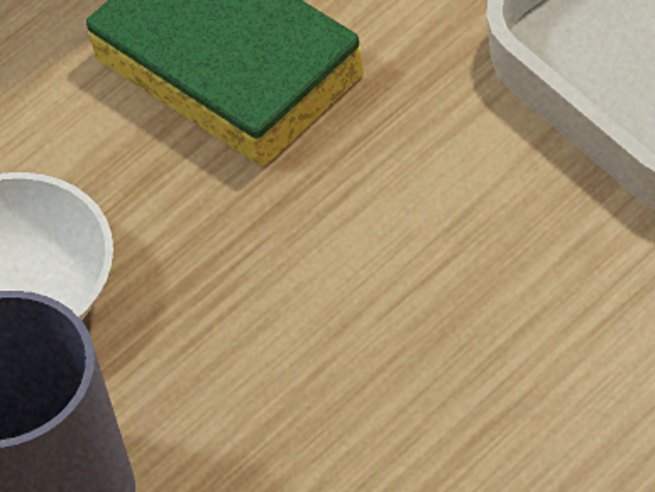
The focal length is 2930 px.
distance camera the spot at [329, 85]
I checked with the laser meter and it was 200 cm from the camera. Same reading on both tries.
200 cm
